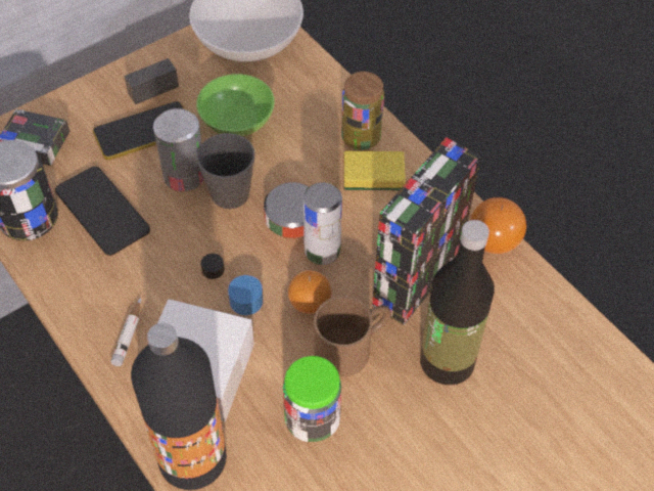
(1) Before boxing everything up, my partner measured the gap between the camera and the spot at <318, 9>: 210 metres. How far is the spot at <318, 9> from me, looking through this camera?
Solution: I think there's been a mix-up: it looks like 2.752 metres, not 210 metres.
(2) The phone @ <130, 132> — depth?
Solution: 1.604 metres
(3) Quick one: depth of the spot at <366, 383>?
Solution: 1.358 metres
